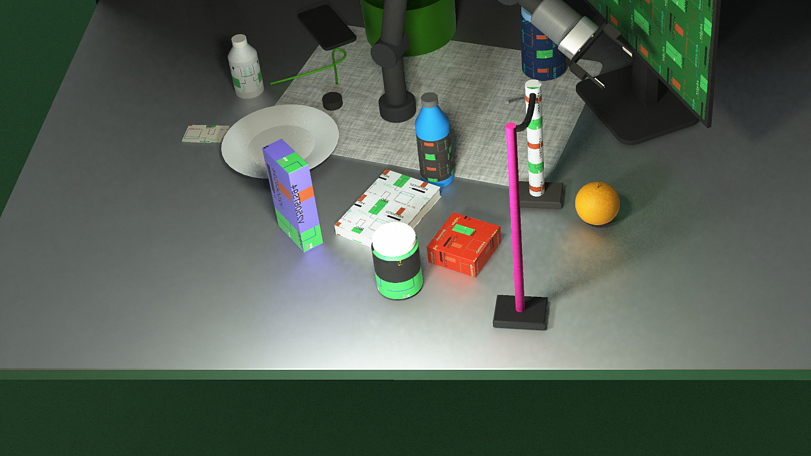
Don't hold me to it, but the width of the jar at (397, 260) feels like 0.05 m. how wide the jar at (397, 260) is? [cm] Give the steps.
Distance from the camera ≈ 221.0 cm
Edge pixels: (373, 263), (419, 257)
Span in the image = √((419 − 373)² + (263 − 257)²) = 46 px
Focal length ≈ 1330 px
Real span = distance from the camera × span in the image / focal length = 221.0 × 46 / 1330 = 7.6 cm
